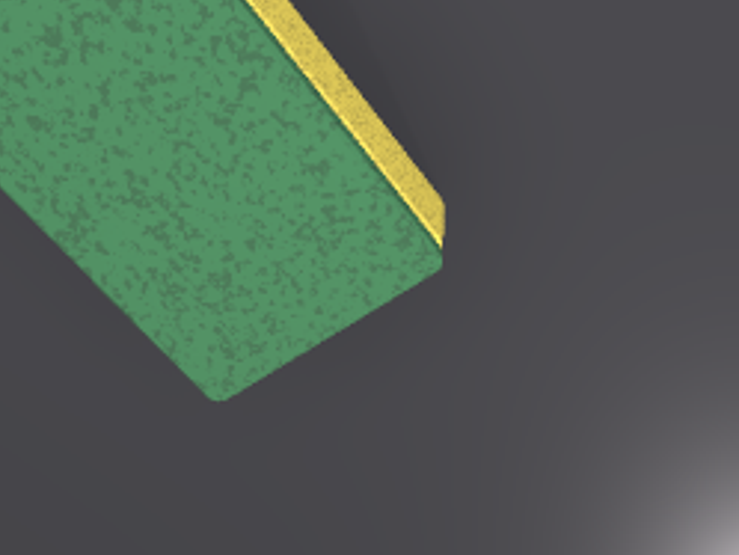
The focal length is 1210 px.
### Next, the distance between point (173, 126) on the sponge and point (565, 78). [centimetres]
approximately 8.8 cm

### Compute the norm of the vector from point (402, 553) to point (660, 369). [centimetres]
approximately 9.5 cm

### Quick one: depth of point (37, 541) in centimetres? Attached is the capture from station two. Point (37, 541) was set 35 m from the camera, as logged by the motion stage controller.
About 35.2 cm, going by the photo. Is 35 m a typo?

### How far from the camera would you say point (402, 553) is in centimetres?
approximately 34.7 cm

